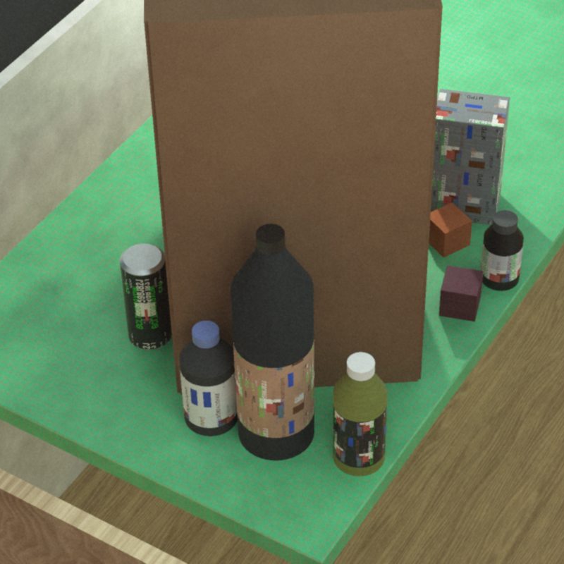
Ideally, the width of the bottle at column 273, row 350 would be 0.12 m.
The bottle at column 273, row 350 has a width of 0.09 m.
